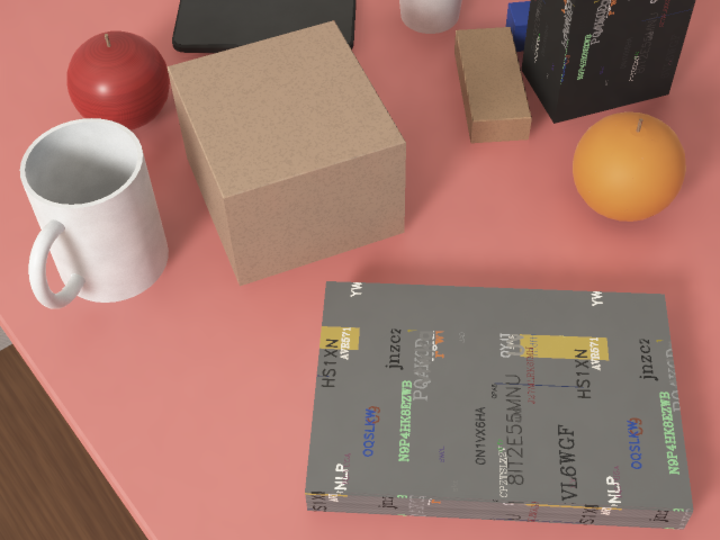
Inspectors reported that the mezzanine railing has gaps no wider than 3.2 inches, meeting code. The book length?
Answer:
around 8.5 inches
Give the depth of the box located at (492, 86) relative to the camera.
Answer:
around 31.4 inches
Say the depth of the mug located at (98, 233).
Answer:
around 25.9 inches
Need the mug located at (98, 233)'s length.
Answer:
around 4.8 inches
